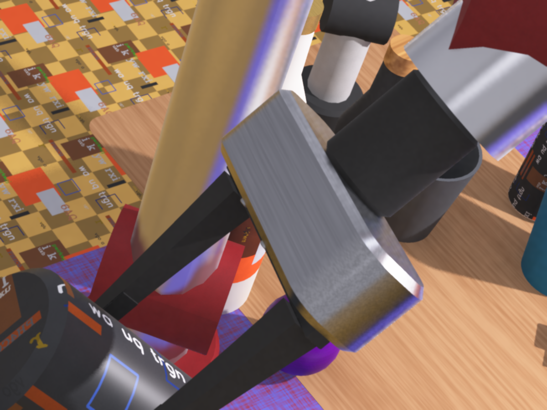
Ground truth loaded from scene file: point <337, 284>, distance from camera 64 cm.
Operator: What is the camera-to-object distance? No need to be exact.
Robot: 64 cm
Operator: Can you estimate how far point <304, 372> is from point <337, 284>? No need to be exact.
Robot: 57 cm
